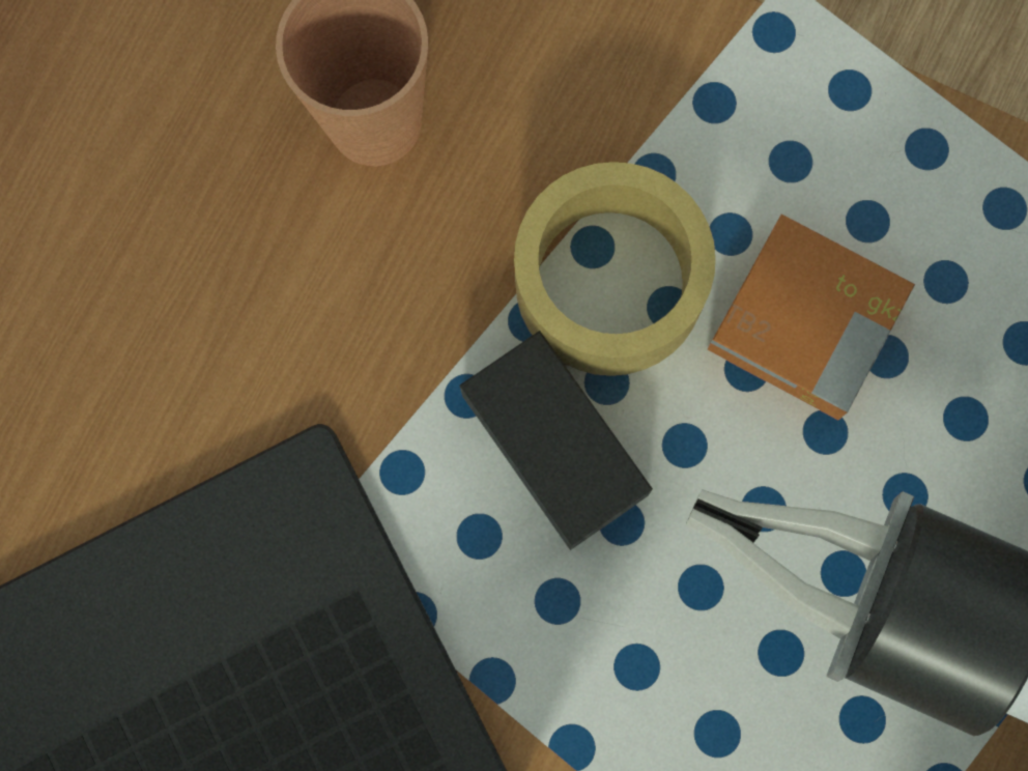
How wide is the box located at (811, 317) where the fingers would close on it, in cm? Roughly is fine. It measures about 8cm.
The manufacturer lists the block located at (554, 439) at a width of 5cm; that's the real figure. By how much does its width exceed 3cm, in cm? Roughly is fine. That comes to 2cm.
